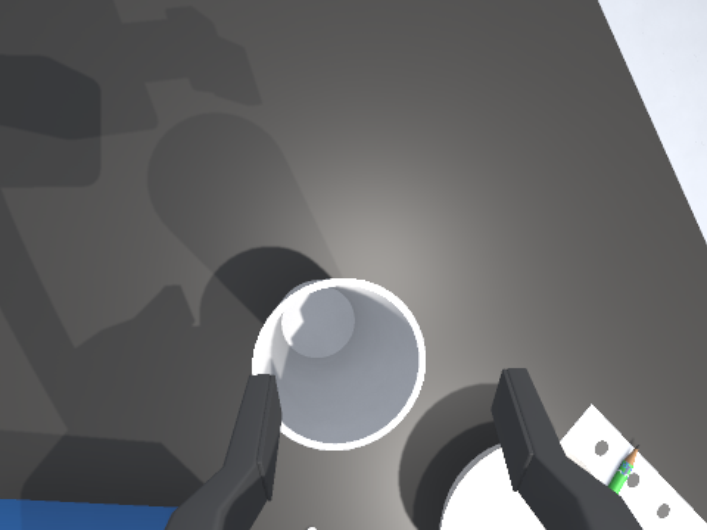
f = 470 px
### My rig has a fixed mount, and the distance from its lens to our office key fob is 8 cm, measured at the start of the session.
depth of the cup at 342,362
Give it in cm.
Close to 27.1 cm.

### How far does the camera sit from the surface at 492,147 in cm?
30.1 cm from the camera.

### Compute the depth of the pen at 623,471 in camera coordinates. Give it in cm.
About 32.8 cm.

